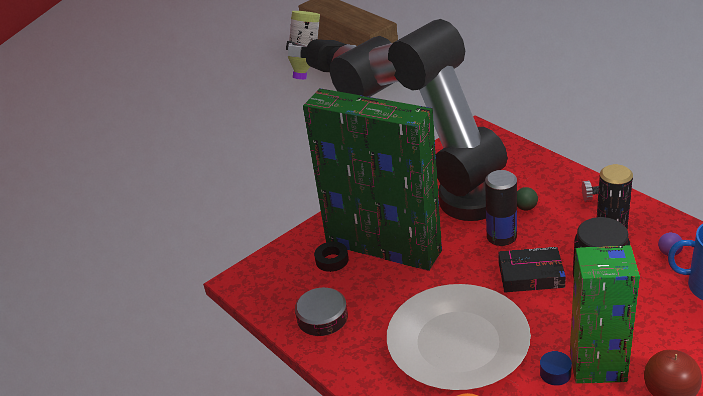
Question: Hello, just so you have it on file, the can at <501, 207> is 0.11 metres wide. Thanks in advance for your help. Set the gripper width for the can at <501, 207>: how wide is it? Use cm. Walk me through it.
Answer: Real size = 11.0 cm, as given
So the width is 11.0 cm.
